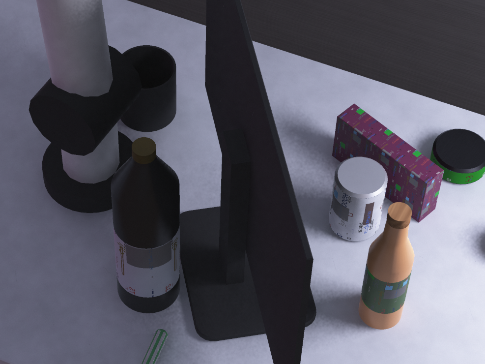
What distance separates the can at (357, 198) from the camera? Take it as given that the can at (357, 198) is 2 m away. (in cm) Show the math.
Distance from the camera ≈ 200.0 cm (given)
No estimate is needed, so the answer is 200.0 cm.
